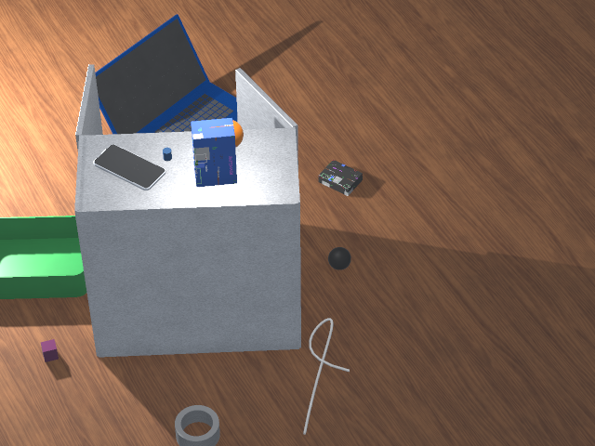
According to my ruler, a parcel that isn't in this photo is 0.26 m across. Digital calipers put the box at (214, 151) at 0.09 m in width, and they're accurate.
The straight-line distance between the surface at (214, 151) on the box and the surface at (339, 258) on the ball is 0.66 m.
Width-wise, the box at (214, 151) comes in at 0.09 m.
